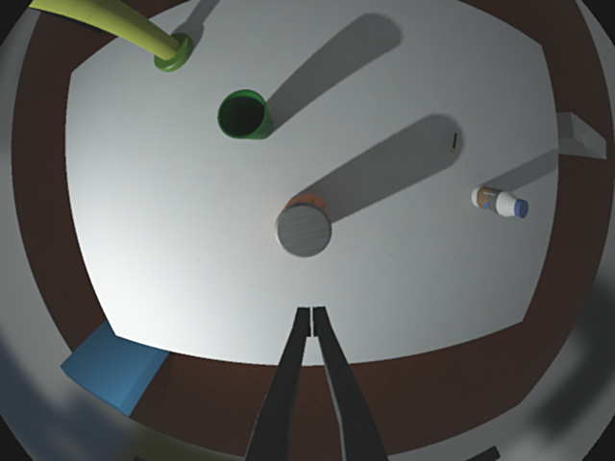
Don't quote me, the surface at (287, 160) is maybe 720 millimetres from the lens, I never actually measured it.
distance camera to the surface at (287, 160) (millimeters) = 359
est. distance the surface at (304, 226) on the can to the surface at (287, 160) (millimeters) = 141
